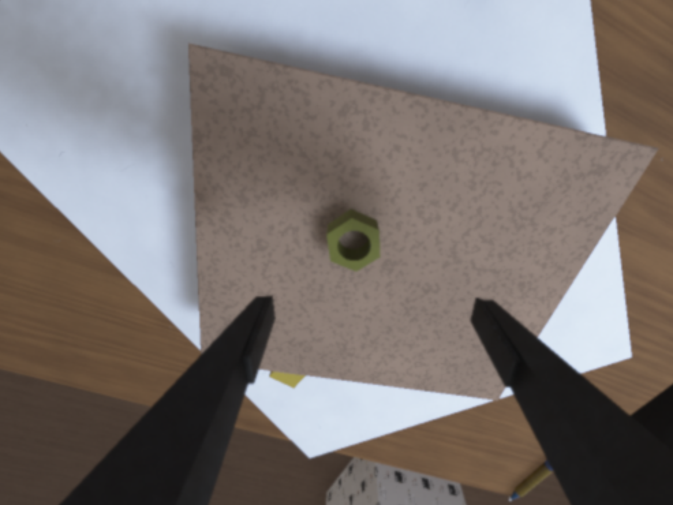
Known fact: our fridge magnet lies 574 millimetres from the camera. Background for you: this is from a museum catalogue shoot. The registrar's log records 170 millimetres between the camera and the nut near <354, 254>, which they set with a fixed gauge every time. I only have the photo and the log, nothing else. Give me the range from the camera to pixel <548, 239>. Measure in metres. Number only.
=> 0.17
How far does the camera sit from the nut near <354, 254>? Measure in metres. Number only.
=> 0.17
